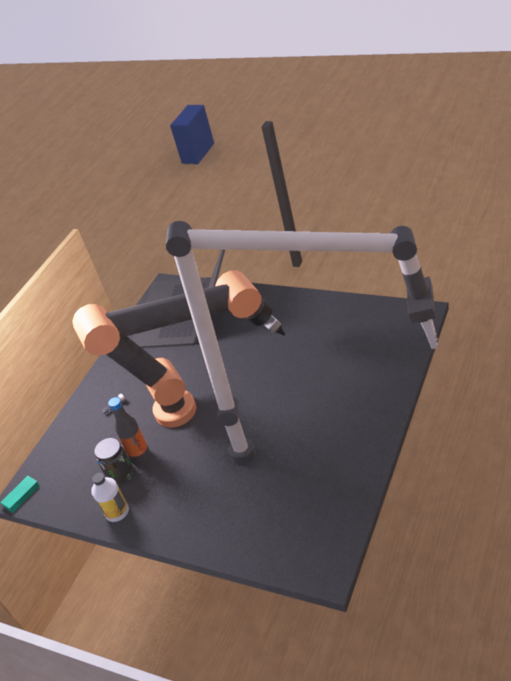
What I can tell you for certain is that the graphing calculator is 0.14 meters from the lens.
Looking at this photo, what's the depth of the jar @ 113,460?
2.11 meters

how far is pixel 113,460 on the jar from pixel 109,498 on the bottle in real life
0.12 meters

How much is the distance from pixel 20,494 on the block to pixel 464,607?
1.53 meters

